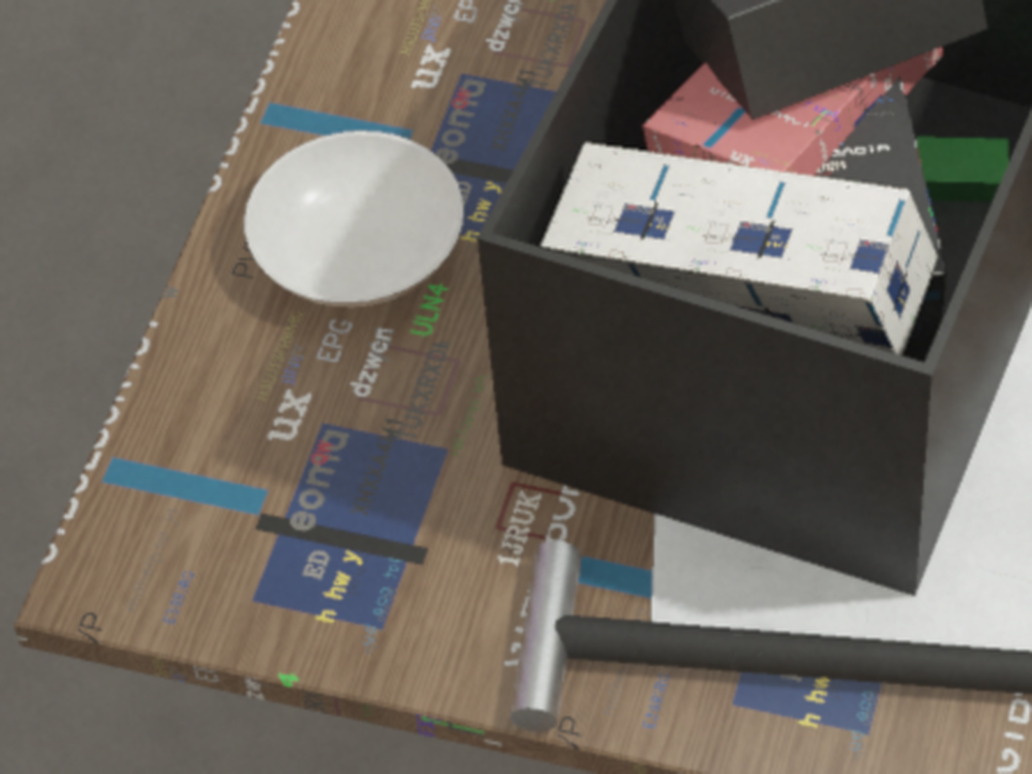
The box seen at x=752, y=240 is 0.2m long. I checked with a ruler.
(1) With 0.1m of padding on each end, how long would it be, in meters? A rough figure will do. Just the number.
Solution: 0.4
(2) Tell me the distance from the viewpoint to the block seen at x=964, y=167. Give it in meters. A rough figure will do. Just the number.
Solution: 2
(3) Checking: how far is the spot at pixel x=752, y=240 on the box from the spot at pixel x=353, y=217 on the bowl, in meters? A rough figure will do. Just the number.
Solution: 0.4
